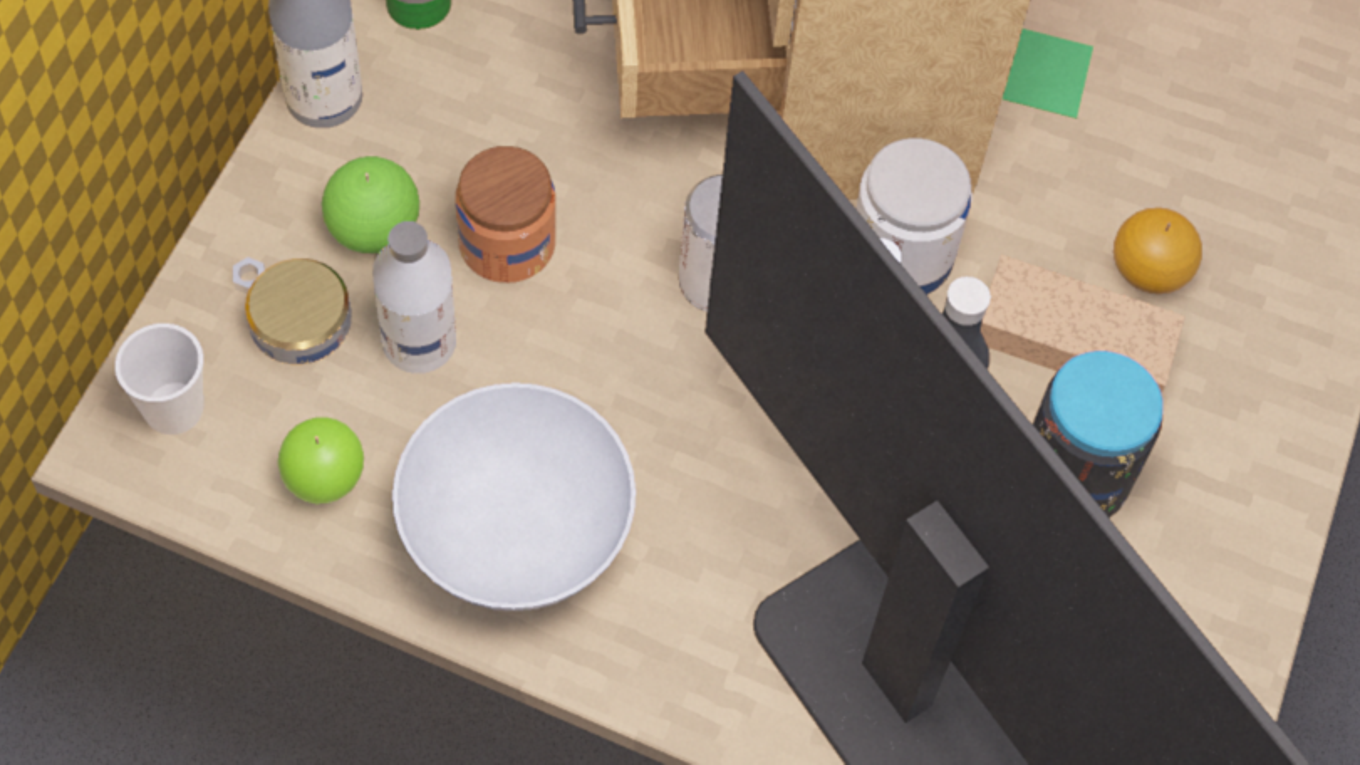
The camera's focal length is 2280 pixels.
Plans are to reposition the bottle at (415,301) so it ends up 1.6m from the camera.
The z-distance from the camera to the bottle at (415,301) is 1.8m.
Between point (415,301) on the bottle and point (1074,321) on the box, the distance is 0.5m.
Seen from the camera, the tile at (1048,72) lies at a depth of 2m.
